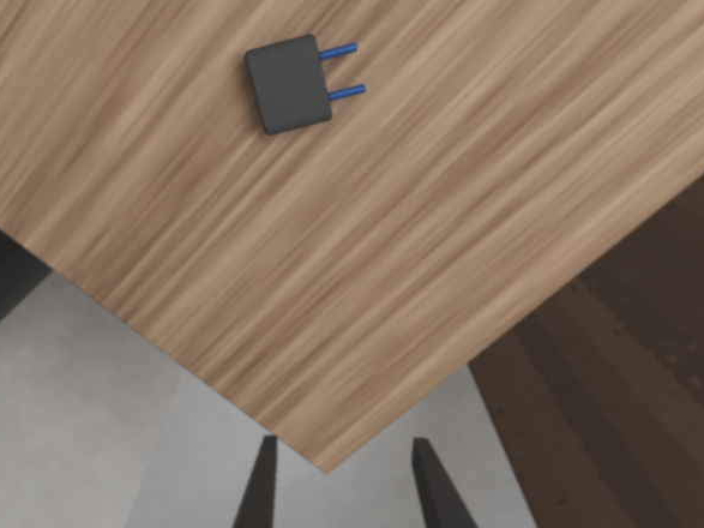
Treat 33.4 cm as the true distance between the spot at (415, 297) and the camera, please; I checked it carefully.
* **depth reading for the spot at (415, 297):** 33.4 cm
